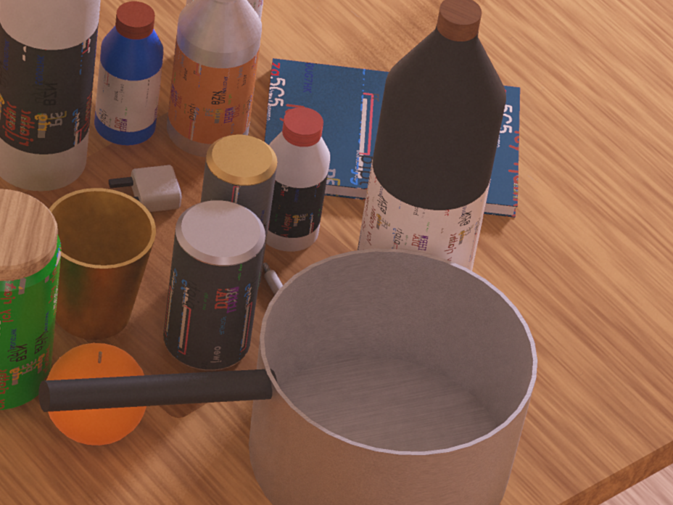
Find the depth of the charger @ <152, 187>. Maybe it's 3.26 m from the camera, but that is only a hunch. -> I'd estimate 2.77 m.
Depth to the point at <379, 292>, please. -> The point at <379, 292> sits about 2.65 m away.
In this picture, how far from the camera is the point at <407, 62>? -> Maybe 2.55 m.
